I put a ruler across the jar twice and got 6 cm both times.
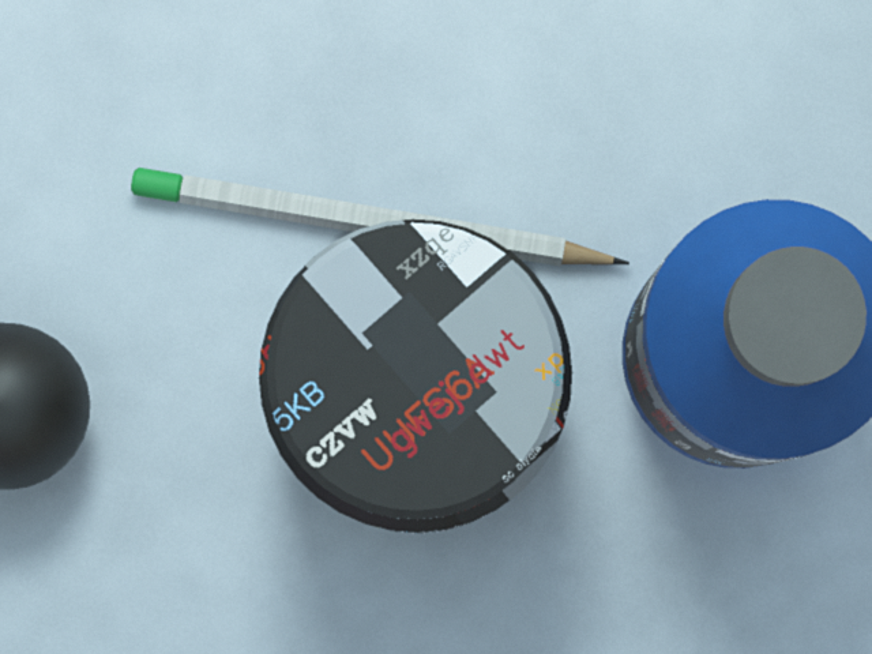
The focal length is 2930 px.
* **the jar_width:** 6 cm
